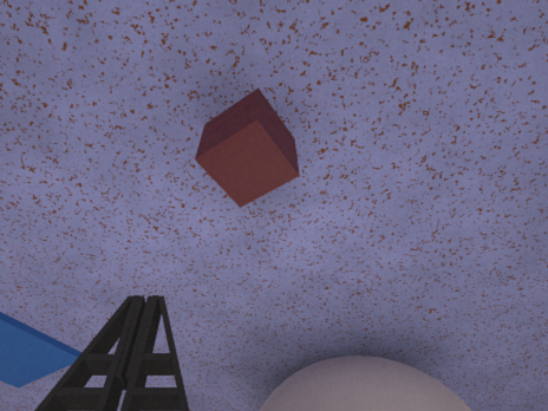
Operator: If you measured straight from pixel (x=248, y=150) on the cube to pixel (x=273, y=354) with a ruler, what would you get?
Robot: Estimated: 9.1 in.
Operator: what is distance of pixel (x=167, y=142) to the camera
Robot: It's about 6.9 in away.
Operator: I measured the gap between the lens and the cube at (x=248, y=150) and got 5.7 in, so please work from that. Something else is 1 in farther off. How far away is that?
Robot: That would be 6.7 in.
